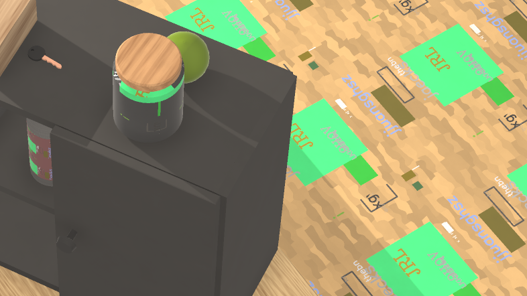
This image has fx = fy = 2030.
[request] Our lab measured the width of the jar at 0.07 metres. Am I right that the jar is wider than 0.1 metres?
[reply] No.
